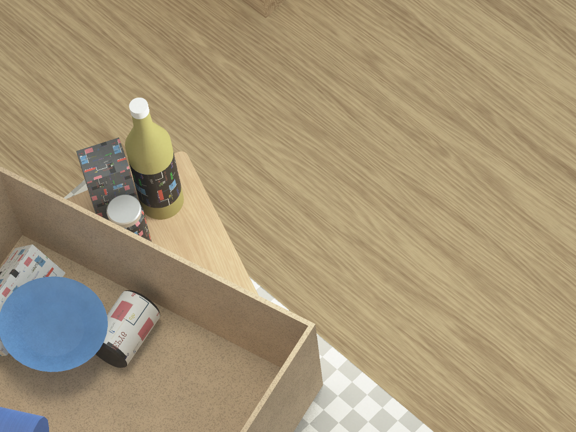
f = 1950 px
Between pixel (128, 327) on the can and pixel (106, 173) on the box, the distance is 25 cm.
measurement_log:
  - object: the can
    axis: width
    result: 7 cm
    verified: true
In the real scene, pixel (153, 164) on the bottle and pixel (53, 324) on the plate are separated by 30 cm, point to point.
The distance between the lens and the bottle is 316 cm.
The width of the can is 7 cm.
